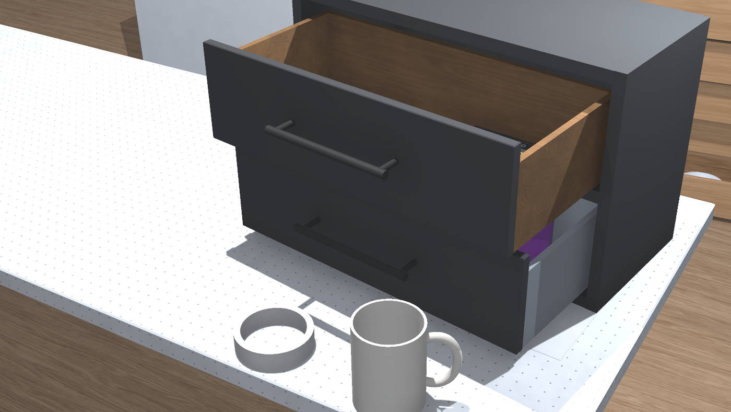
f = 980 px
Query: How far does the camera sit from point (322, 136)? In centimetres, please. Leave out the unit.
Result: 108.5
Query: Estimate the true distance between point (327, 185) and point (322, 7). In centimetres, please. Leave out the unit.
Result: 28
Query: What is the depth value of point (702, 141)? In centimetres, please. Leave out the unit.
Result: 295.5
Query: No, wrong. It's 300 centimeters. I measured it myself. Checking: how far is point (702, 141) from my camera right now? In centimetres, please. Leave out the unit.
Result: 300
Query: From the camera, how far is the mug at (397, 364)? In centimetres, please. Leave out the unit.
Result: 98.8
